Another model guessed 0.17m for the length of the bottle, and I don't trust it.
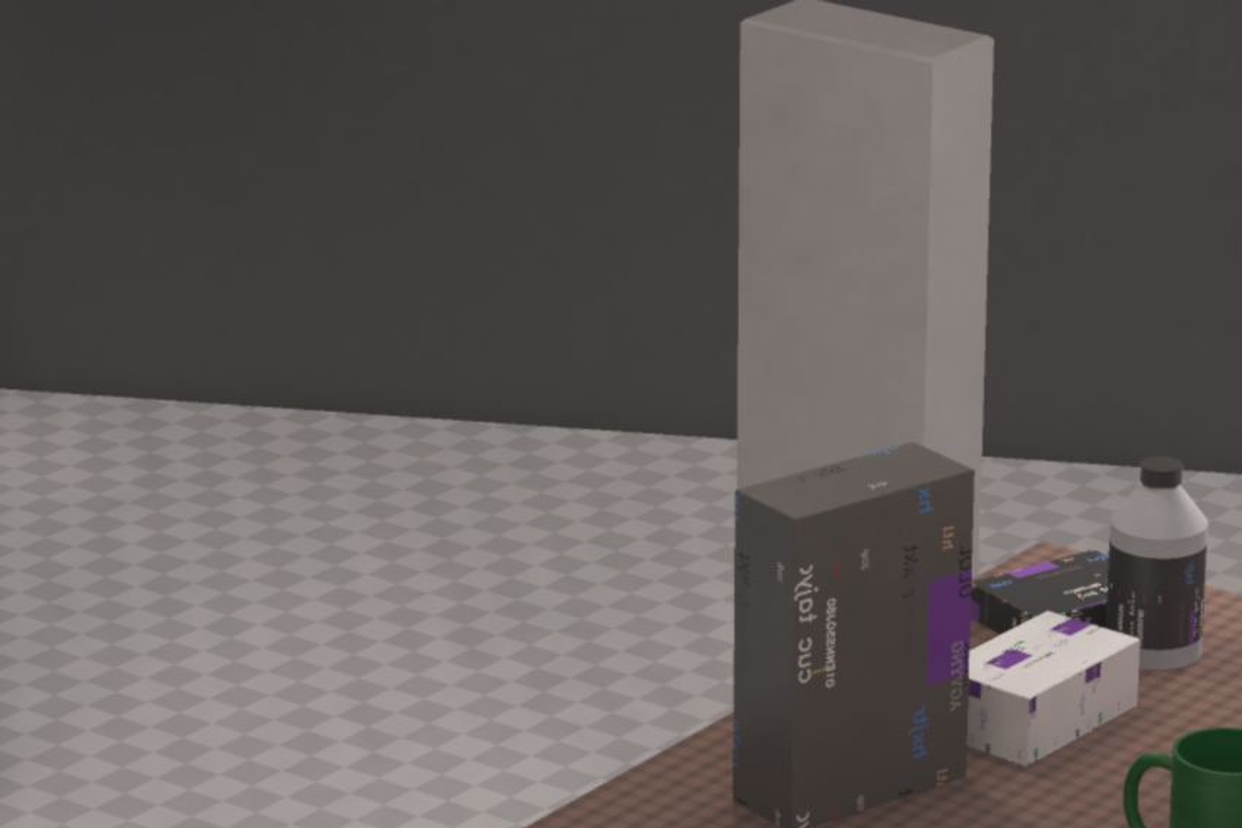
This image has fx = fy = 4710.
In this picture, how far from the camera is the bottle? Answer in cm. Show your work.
Real size ≈ 15.2 cm
Opposite edges: (1152, 668), (1161, 458)
Apparent size = √((1161 − 1152)² + (668 − 458)²) = 210 px
Depth = focal length × real size ÷ apparent size = 4710 × 15.2 ÷ 210 = 340.9 cm
